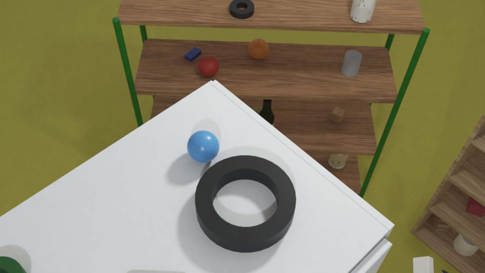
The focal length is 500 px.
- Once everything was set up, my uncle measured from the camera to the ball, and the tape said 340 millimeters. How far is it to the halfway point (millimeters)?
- 170 millimeters
